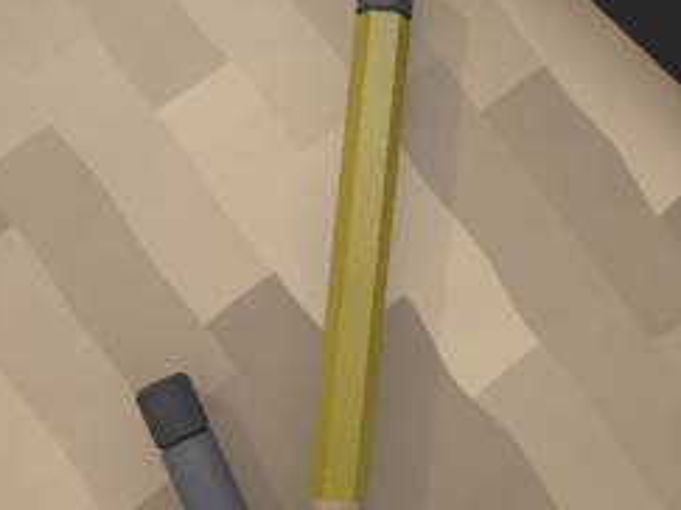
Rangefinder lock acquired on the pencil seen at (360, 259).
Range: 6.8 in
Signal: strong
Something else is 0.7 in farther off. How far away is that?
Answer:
7.5 in
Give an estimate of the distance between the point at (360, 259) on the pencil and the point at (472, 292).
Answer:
about 0.9 in
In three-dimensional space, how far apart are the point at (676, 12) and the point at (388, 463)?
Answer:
about 3.6 in
